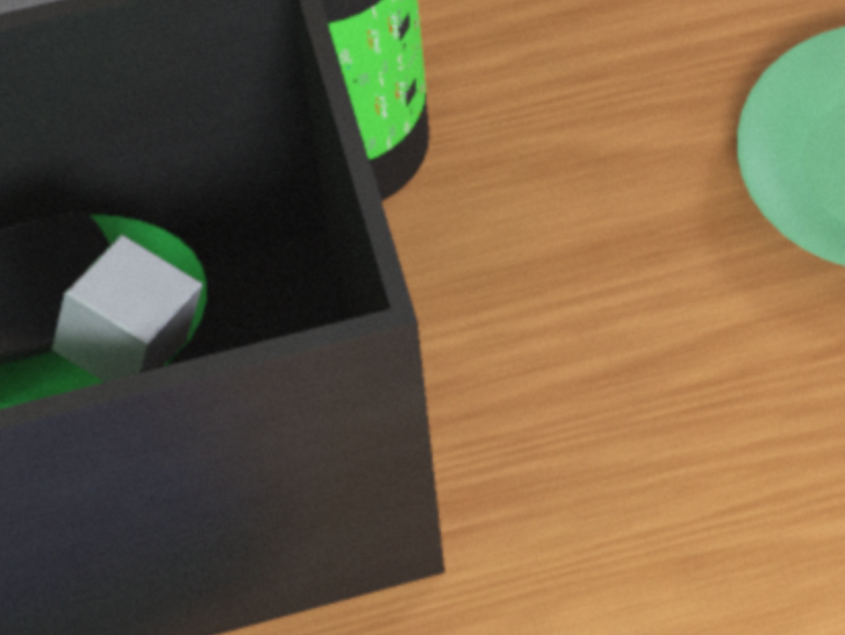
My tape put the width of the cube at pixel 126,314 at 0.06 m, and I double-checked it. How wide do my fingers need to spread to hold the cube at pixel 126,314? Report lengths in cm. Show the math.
Real size ≈ 6.0 cm (given)
There's nothing to calculate: the width is 6.0 cm.
